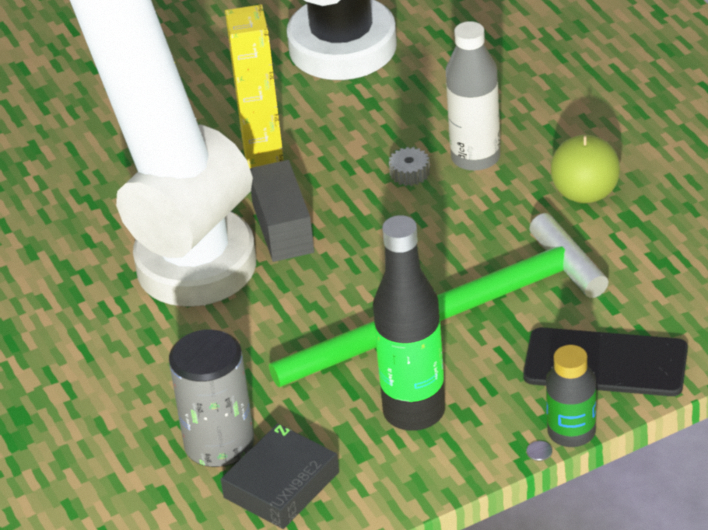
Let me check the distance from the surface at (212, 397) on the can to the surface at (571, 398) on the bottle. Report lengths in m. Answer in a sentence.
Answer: I get 0.33m.
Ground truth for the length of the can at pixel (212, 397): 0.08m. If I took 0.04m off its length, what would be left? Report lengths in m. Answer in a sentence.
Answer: That would be 0.04m.
